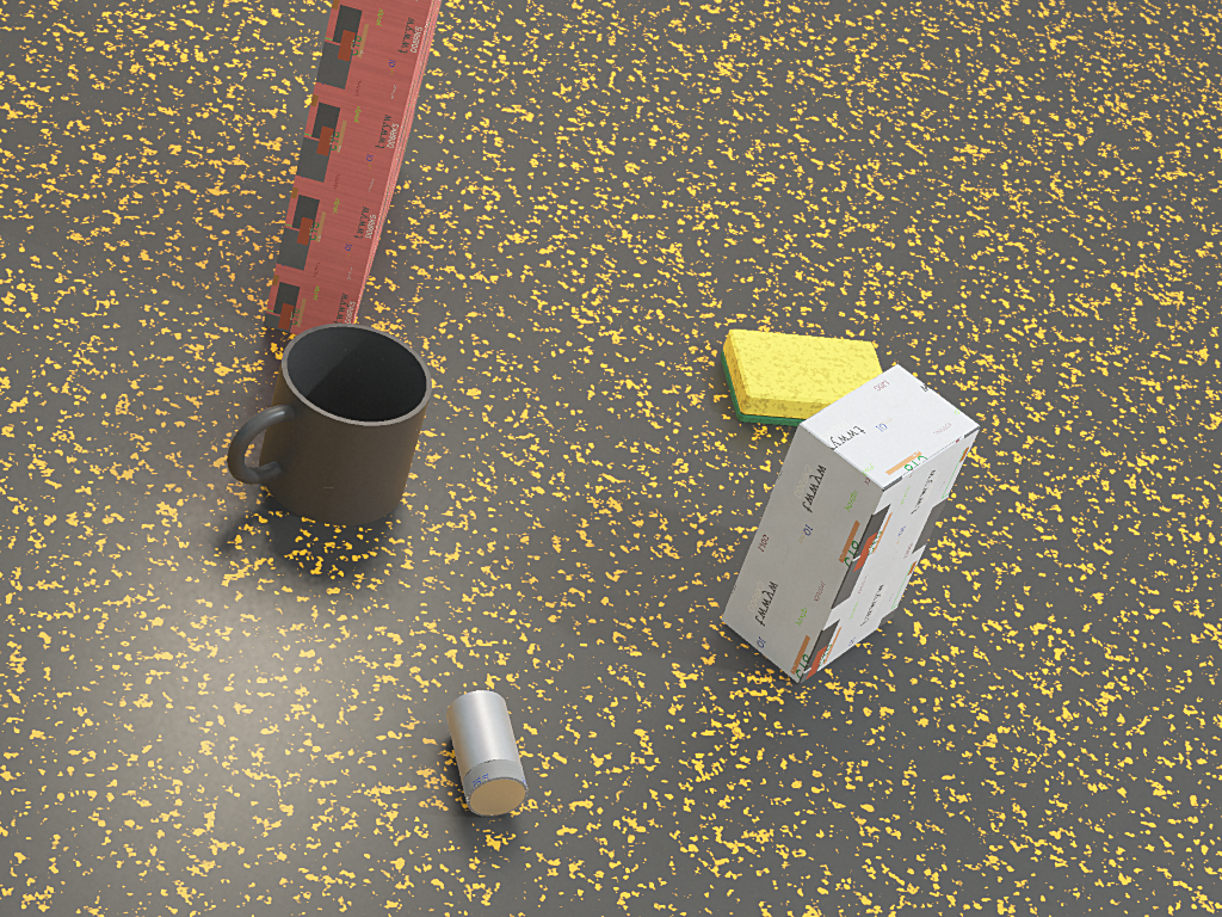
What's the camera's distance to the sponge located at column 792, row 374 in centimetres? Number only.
174
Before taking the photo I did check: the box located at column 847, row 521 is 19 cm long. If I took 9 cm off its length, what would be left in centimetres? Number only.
10
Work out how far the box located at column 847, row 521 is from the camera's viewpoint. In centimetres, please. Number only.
152
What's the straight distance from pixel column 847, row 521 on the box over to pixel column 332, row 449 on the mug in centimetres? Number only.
30
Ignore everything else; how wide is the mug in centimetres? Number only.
9
